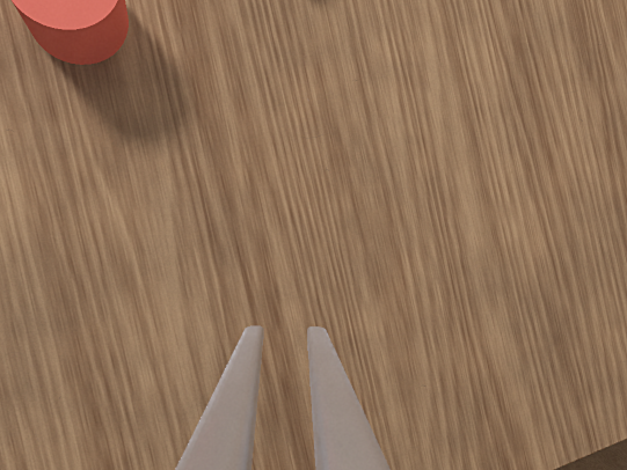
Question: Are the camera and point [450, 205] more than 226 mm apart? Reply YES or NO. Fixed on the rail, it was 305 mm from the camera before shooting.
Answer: YES

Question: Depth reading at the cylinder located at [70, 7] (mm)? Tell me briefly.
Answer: 208 mm from the camera.

